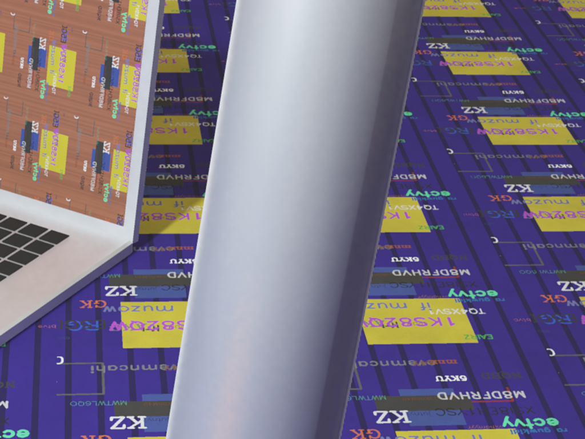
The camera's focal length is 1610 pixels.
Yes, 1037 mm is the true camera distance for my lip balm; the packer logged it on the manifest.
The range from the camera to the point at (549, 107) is 1499 mm.
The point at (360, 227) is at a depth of 587 mm.
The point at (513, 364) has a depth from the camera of 1084 mm.
